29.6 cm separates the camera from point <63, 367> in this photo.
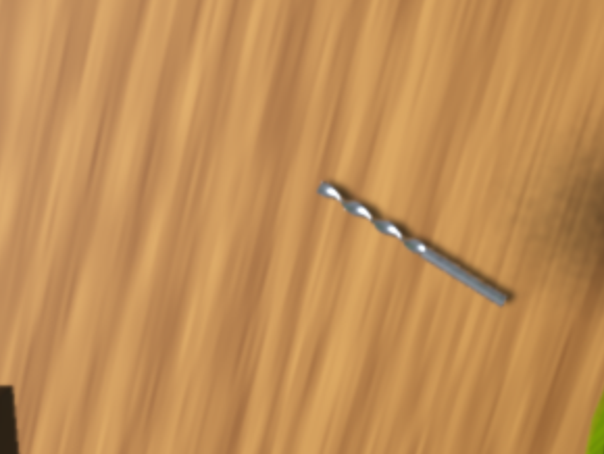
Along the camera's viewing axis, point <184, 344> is 29 cm out.
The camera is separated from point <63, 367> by 29.6 cm.
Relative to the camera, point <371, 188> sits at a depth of 27.4 cm.
